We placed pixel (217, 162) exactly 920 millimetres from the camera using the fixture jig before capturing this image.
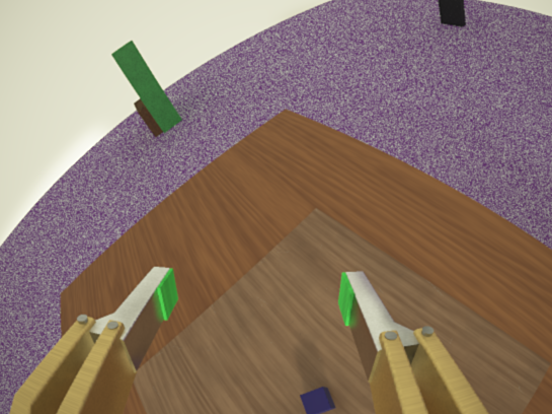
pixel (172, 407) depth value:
441 millimetres
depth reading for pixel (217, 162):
920 millimetres
